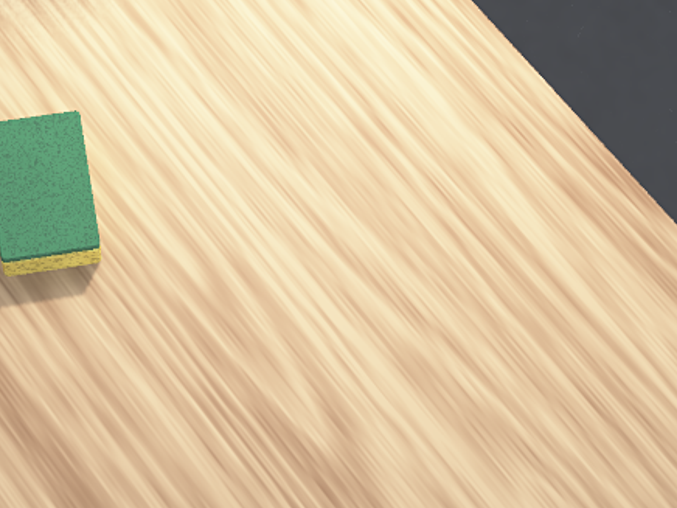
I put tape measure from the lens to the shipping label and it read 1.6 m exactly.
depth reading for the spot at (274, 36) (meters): 1.4
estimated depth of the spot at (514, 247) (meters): 1.3
